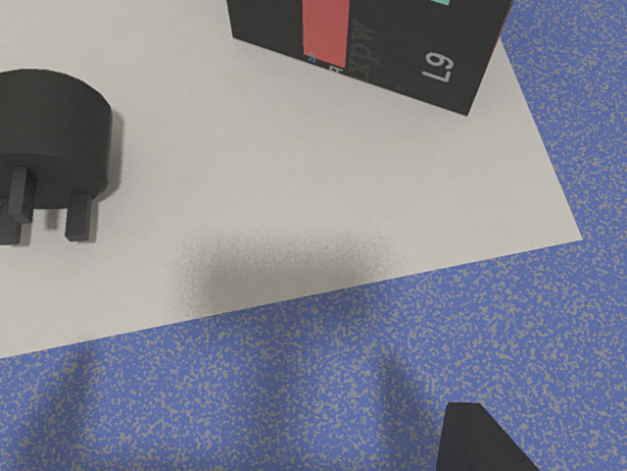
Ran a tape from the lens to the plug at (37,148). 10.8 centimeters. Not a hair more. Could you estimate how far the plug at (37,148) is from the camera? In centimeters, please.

10.8 centimeters

